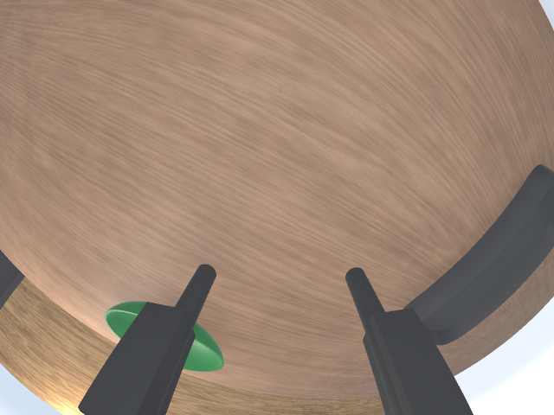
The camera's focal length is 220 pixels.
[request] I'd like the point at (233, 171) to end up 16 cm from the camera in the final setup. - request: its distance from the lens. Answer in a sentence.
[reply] The depth is 13.5 cm.
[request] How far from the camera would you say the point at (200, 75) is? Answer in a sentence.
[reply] I'd say 10.5 cm.
